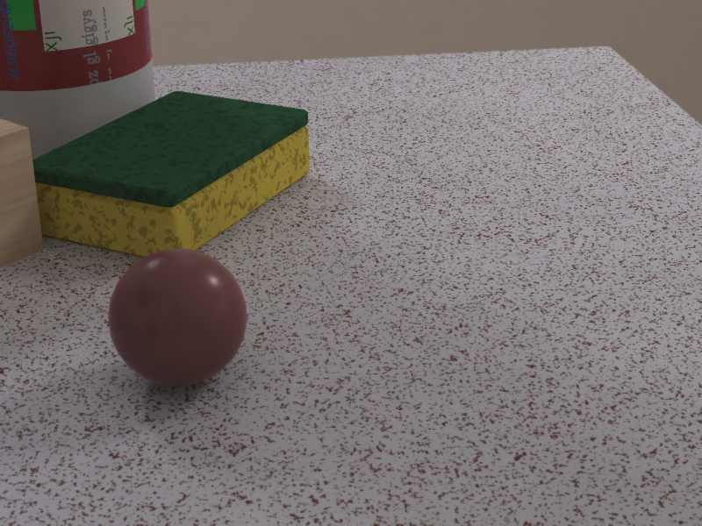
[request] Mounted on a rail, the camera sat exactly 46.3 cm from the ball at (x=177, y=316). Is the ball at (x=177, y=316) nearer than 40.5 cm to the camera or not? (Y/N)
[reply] N
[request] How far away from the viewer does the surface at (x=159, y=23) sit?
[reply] 373.9 cm
